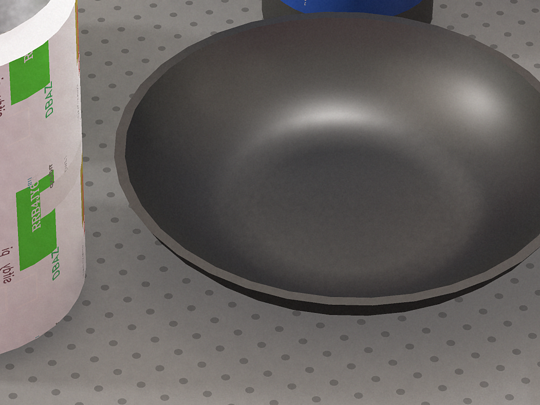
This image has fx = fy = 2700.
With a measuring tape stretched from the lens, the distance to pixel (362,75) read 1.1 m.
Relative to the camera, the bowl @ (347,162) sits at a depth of 1.077 m.
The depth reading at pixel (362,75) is 1.1 m.
